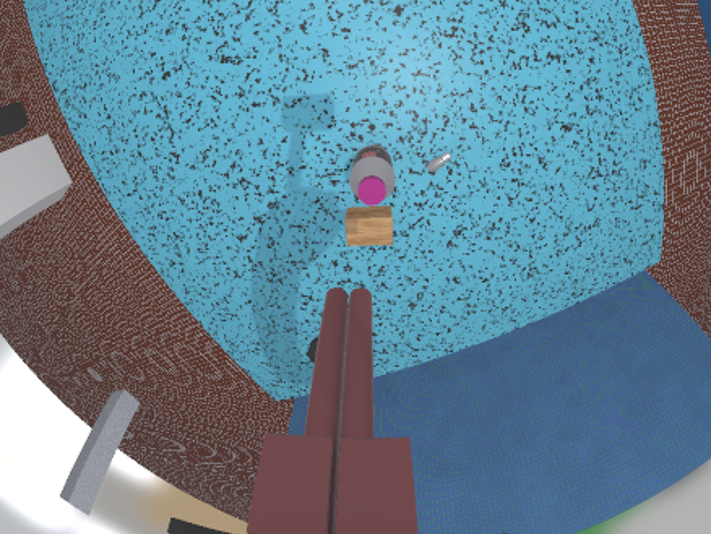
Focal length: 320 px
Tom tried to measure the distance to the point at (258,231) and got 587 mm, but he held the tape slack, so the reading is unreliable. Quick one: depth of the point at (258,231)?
Somewhere near 517 mm.
